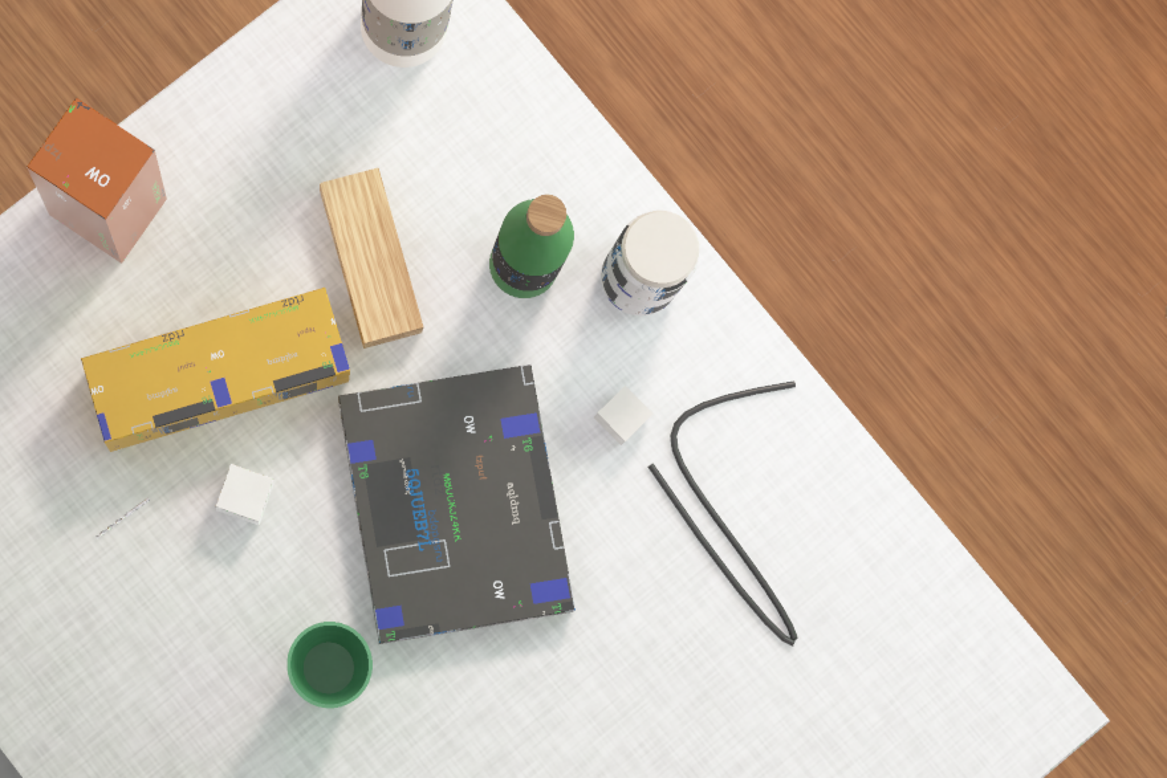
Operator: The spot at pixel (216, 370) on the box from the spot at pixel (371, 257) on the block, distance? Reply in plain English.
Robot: Taking depth into account, the spot at pixel (216, 370) on the box and the spot at pixel (371, 257) on the block are 0.17 m apart.
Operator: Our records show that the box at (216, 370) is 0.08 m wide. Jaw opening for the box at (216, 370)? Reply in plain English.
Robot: Measured across, the box at (216, 370) comes to 0.08 m.
